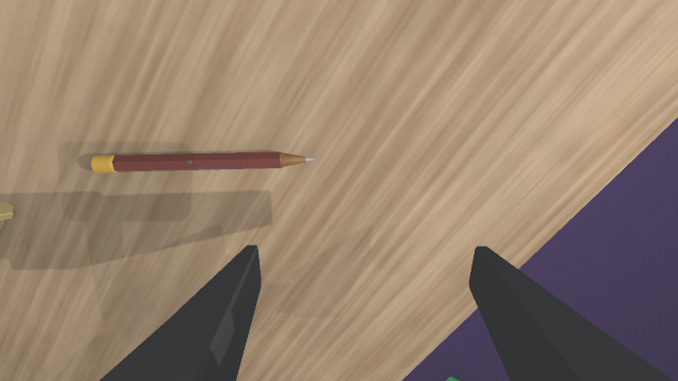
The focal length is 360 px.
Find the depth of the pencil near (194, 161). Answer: About 17 cm.
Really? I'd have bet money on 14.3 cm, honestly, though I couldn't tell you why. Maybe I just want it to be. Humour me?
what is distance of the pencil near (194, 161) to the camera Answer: About 17 cm.
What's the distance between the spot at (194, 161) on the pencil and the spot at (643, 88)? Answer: About 21.8 cm.
